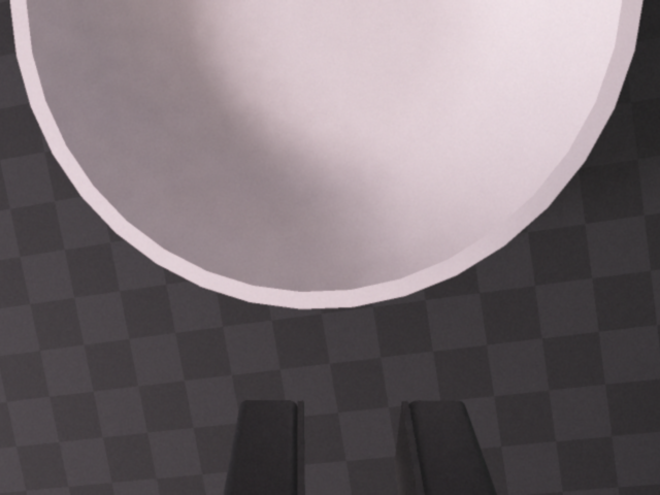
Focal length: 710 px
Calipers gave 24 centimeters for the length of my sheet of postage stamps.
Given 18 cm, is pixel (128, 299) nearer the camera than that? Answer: Yes.
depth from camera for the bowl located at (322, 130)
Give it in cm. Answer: 14.1 cm.
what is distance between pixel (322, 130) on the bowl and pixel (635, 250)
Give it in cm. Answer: 6.5 cm.
